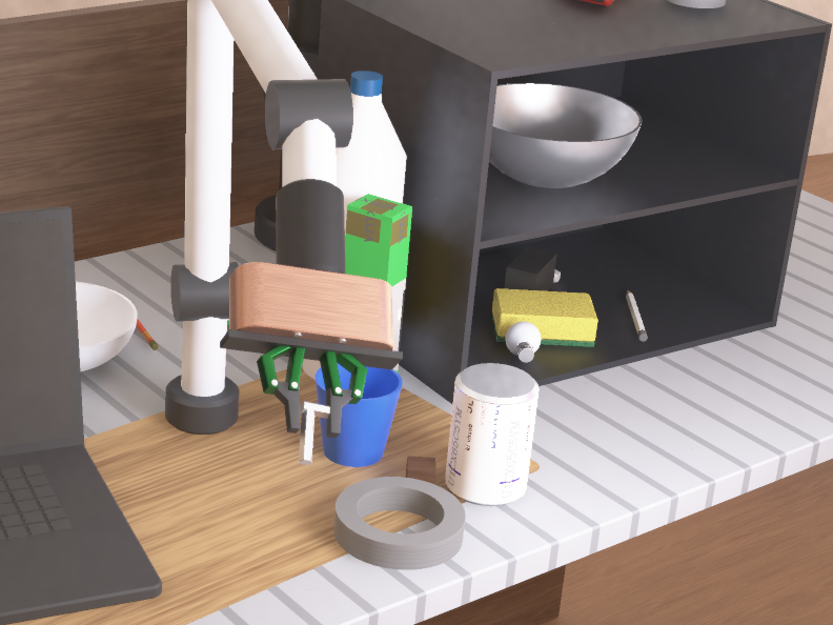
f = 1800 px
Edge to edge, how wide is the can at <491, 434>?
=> 7 cm
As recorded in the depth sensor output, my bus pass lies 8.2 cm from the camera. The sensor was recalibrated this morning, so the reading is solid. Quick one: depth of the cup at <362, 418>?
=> 163 cm
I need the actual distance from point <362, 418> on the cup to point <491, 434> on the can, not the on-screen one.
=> 12 cm
